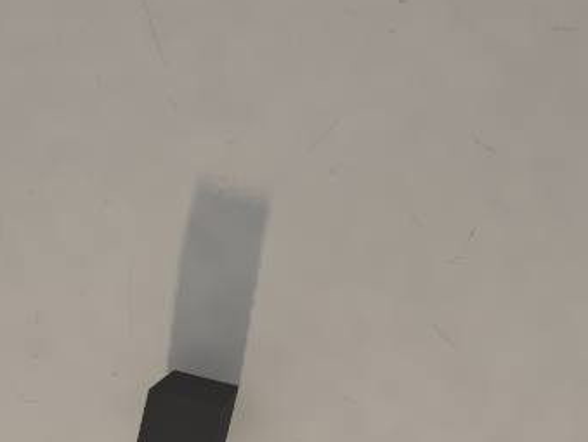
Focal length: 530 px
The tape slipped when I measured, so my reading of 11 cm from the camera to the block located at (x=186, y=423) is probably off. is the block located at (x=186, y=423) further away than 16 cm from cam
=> yes
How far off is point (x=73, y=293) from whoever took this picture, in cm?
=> 24
